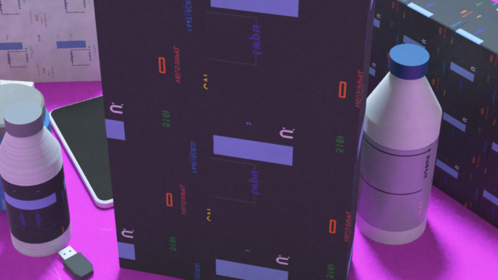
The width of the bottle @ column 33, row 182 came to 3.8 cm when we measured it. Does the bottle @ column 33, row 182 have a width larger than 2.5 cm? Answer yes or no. yes
